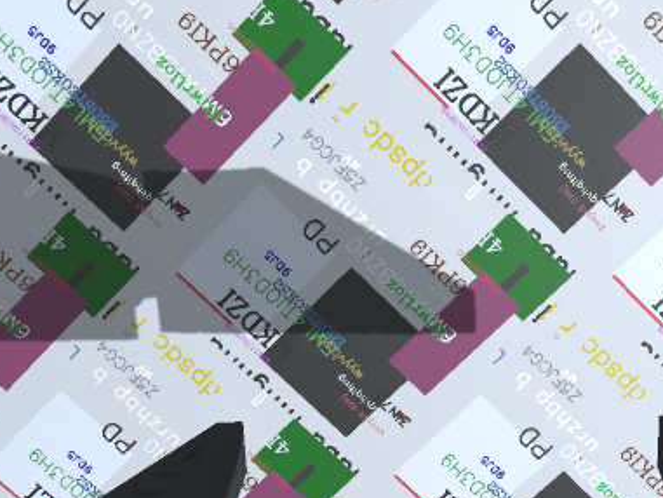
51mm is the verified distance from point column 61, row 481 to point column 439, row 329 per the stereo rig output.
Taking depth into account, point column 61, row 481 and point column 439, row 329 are 51mm apart.
